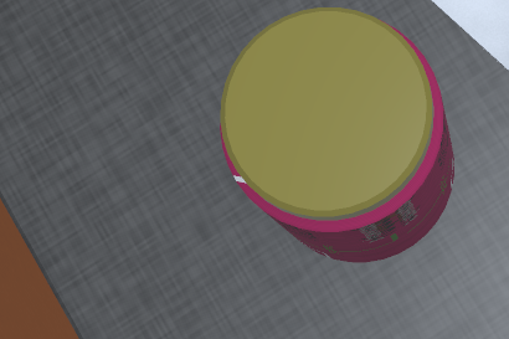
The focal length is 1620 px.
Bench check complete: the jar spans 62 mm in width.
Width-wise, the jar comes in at 62 mm.
